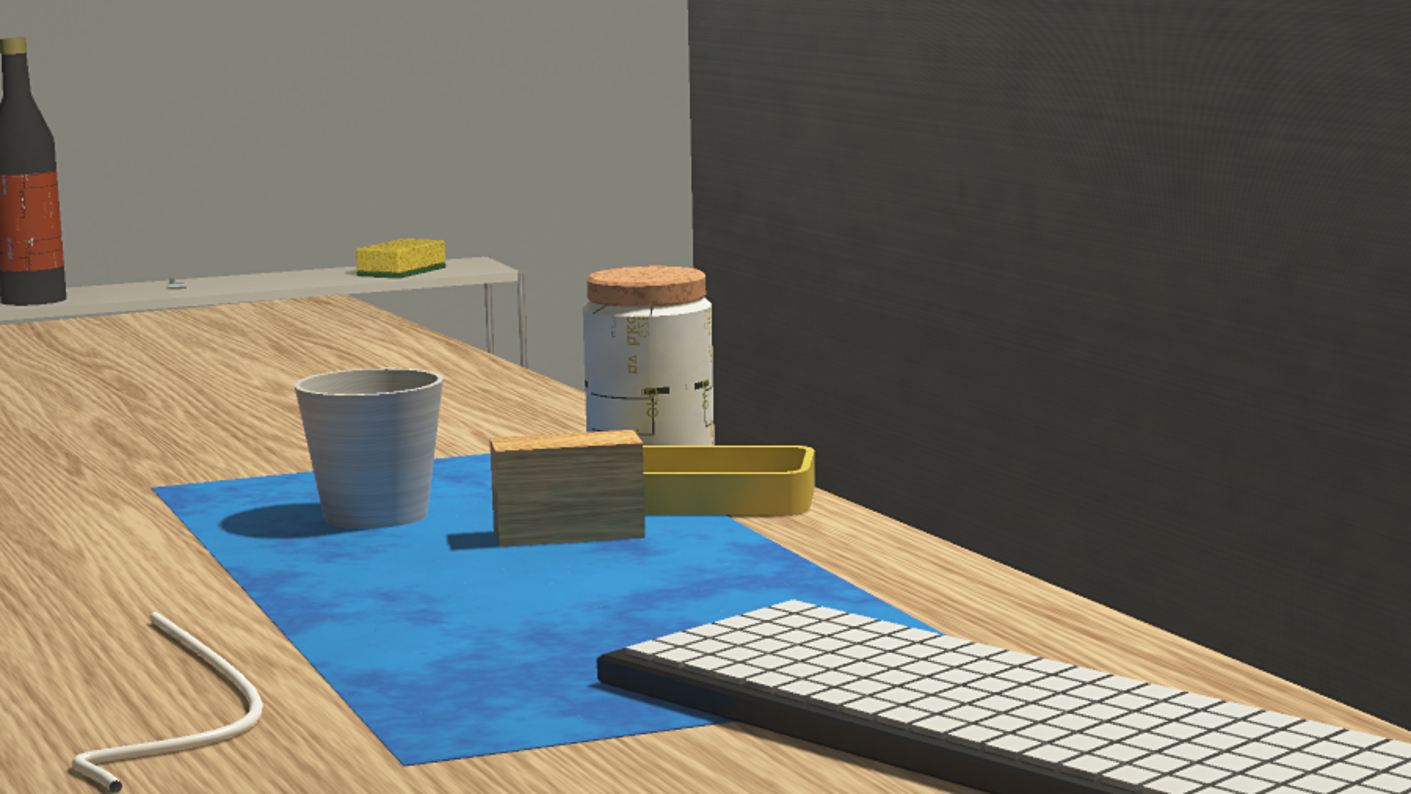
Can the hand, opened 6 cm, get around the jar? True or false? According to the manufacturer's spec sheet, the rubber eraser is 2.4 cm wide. false
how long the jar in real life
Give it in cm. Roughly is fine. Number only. 11
